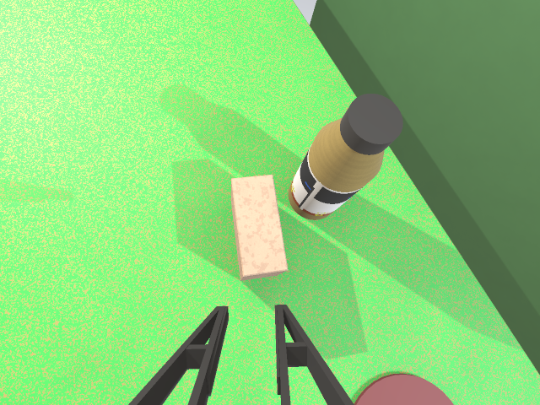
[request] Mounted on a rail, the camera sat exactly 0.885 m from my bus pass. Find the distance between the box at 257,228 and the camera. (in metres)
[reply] 0.22 m.
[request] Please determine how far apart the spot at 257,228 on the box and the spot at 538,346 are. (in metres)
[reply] 0.827 m.
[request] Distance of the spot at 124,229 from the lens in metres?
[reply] 0.265 m.
